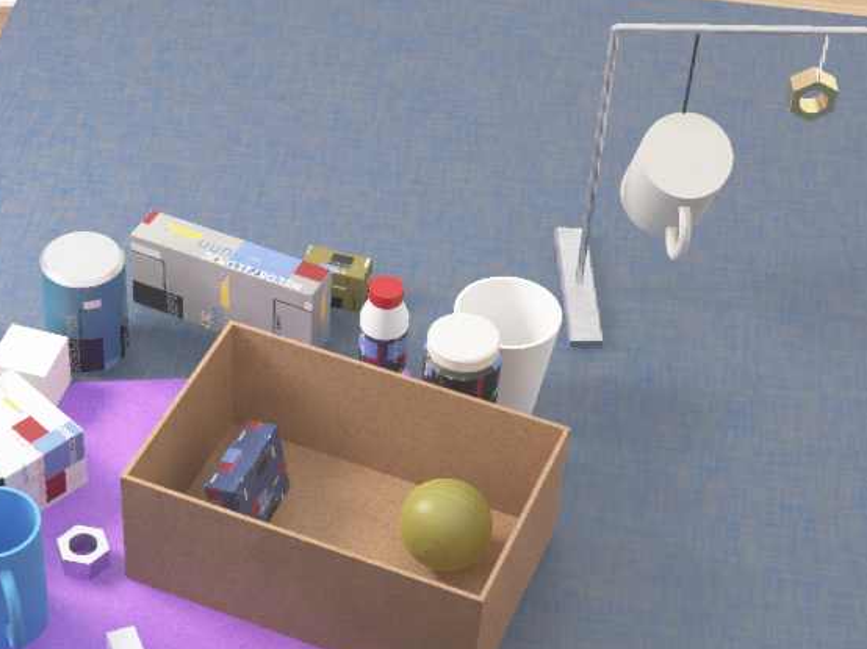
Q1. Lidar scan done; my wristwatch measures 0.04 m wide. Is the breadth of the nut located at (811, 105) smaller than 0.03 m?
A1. No.

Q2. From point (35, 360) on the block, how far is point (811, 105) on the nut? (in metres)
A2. It's about 0.71 m.

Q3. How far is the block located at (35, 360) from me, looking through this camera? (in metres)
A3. 1.85 m, roughly.

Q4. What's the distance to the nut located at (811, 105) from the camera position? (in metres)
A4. Depth: 1.86 m.

